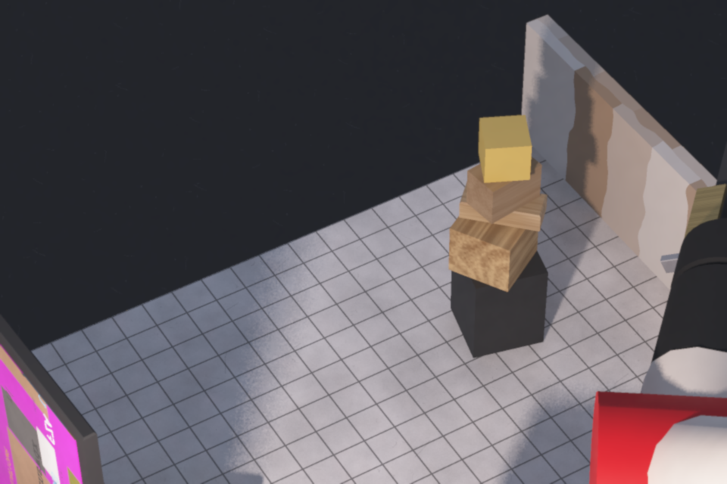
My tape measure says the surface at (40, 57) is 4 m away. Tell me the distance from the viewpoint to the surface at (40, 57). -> 4 m
